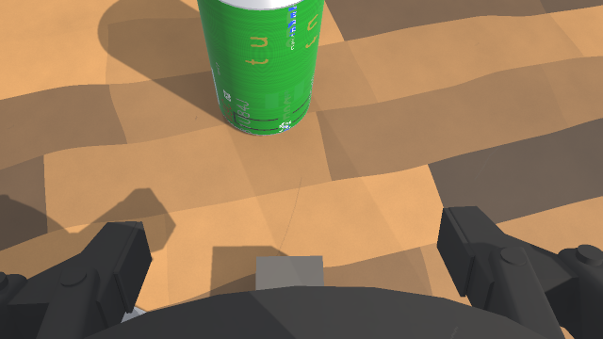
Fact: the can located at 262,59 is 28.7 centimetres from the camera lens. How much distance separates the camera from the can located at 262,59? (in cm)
28.7
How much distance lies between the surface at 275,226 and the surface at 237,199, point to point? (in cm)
3.9
